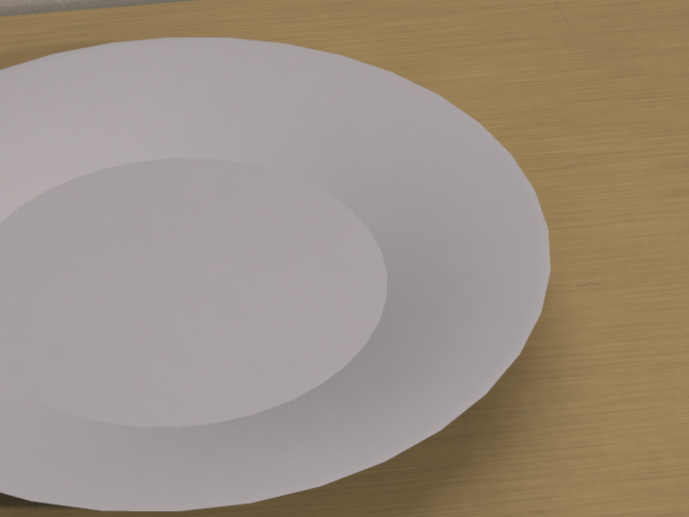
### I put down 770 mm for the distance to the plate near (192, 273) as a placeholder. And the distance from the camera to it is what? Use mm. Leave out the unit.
676

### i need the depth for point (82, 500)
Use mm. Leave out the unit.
592

